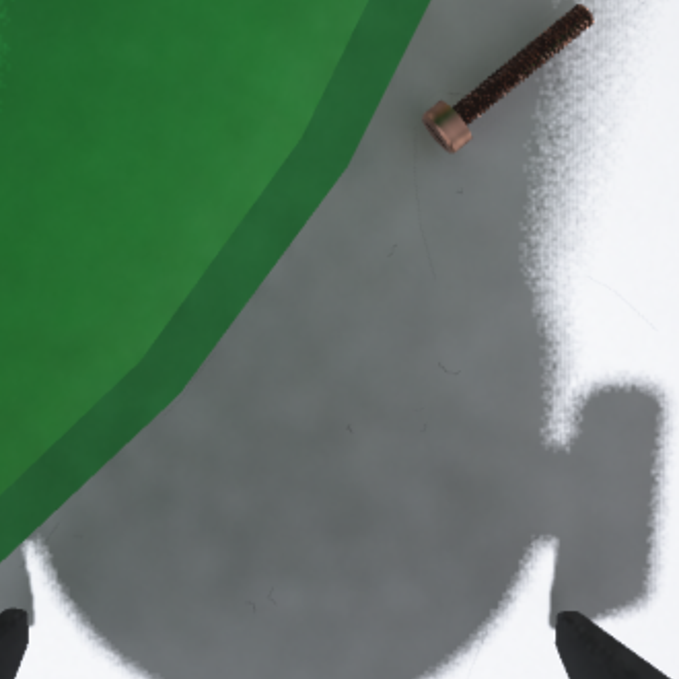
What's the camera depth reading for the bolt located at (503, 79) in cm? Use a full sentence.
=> The range from the camera to the bolt located at (503, 79) is 10.5 cm.
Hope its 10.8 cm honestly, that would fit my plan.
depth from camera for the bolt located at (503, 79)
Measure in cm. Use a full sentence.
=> Measured from the camera, the bolt located at (503, 79) is 10.5 cm away.
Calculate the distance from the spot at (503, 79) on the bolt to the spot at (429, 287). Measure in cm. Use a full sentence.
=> The straight-line distance between the spot at (503, 79) on the bolt and the spot at (429, 287) is 3.4 cm.
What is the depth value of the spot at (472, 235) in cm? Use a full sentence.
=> The spot at (472, 235) has a depth from the camera of 11.6 cm.
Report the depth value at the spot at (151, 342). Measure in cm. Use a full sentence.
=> The spot at (151, 342) has a depth from the camera of 4.1 cm.
